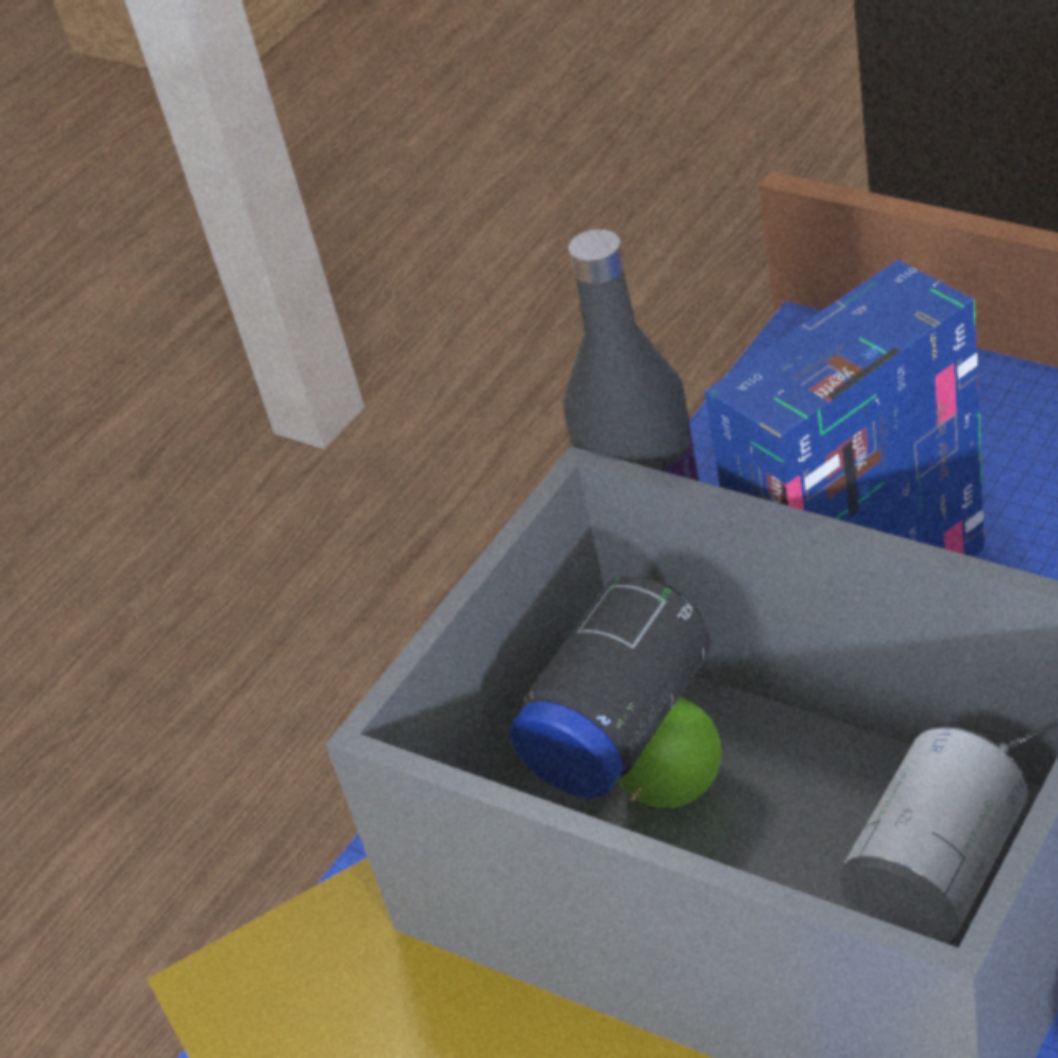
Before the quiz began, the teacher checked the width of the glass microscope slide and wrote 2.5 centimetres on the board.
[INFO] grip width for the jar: 7 centimetres.
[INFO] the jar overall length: 13.3 centimetres.
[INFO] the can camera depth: 117.4 centimetres.
